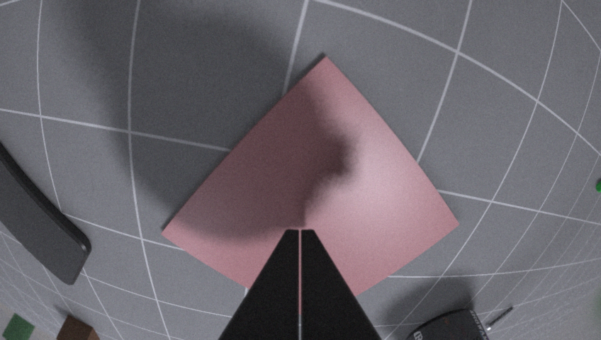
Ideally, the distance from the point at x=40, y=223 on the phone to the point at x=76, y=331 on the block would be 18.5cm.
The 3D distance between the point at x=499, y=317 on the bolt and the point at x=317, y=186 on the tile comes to 27.2cm.
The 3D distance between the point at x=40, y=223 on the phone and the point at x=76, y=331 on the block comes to 16.3cm.
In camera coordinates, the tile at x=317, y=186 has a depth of 10.3cm.
